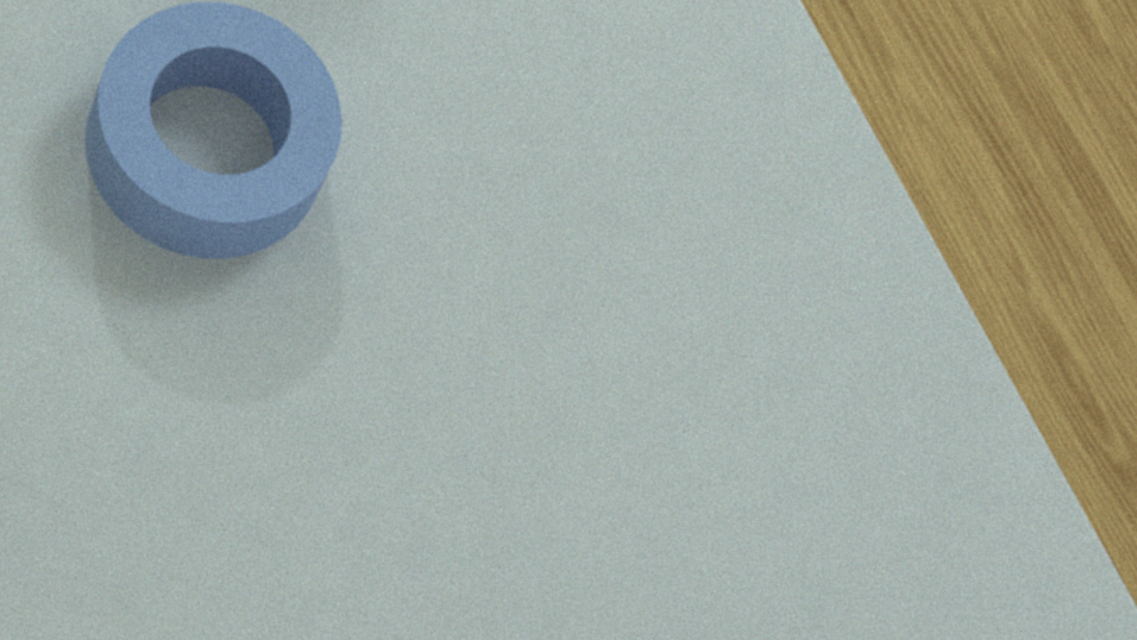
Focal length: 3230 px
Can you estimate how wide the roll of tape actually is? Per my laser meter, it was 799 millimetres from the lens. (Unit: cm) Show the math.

Distance from the camera = 79.9 cm (your figure)
Endpoints: (96, 91), (328, 169)
Span in pixels = √((328 - 96)² + (169 - 91)²) = 245 px
Actual span = distance from the camera · span in pixels / focal length = 79.9 · 245 / 3230 = 6.1 cm
